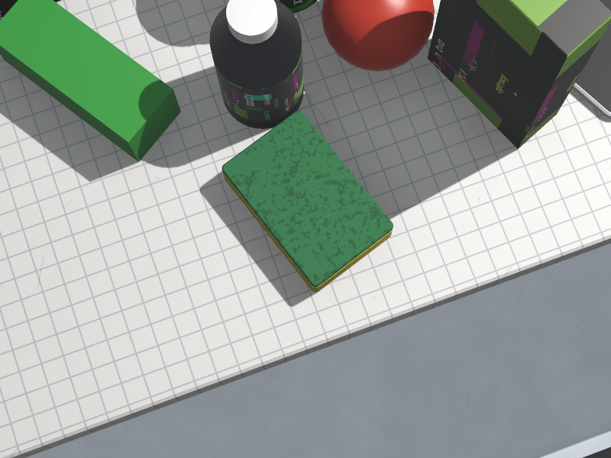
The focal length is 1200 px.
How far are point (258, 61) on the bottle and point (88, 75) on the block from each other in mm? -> around 132 mm
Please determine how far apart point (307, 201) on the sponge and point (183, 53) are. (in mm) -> around 146 mm
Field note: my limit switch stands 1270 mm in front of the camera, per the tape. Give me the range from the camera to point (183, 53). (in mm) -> around 847 mm
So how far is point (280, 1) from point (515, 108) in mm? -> around 178 mm
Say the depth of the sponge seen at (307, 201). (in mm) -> around 794 mm
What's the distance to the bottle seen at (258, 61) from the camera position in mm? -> around 731 mm
